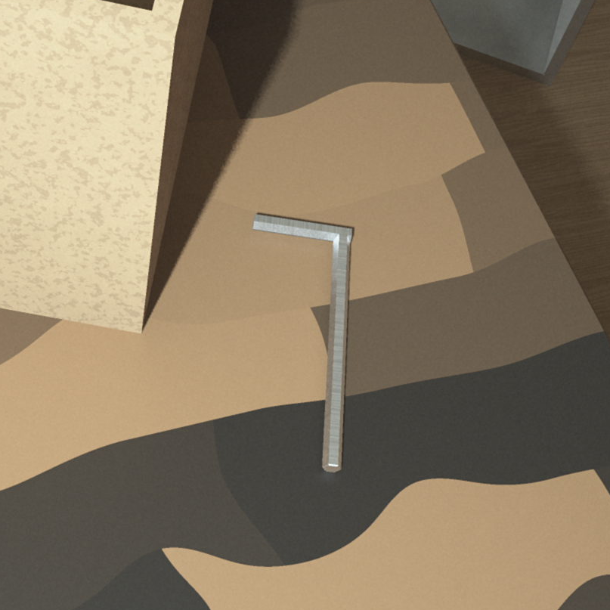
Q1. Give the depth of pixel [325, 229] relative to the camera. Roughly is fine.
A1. 36cm

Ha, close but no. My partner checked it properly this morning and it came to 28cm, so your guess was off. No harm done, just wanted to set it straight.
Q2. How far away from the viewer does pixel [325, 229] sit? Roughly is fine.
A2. 28cm

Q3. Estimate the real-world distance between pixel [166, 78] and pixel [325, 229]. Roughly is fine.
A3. 10cm

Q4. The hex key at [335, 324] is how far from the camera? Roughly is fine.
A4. 27cm

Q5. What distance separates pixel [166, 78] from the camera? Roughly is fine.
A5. 19cm

